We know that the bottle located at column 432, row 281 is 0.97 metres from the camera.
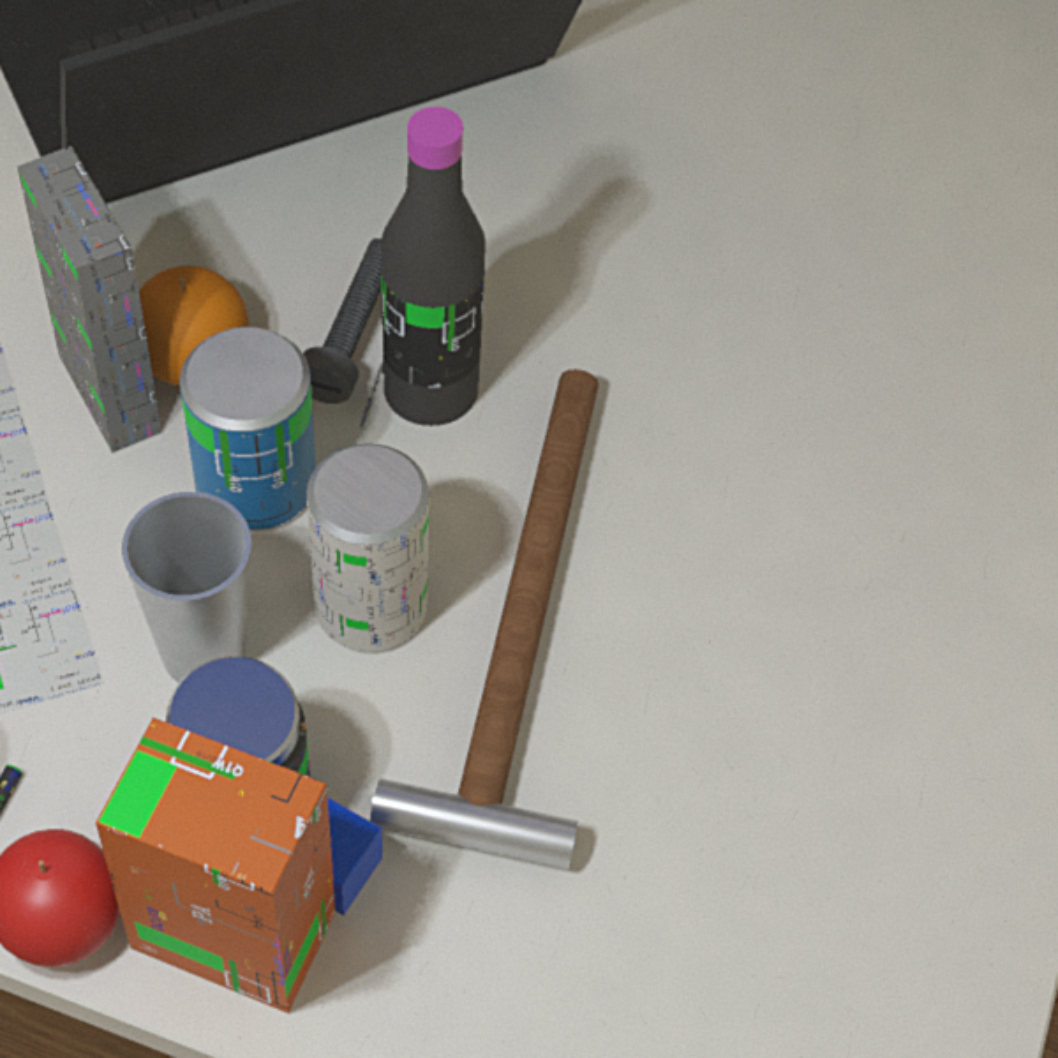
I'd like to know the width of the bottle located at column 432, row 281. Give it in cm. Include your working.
Distance ≈ 97.0 cm (given)
Edges: (381, 266), (484, 266)
Size in the image = 484 − 381 = 103 px
Focal length ≈ 2110 px
True size = distance × size in the image / focal length = 97.0 × 103 / 2110 = 4.7 cm
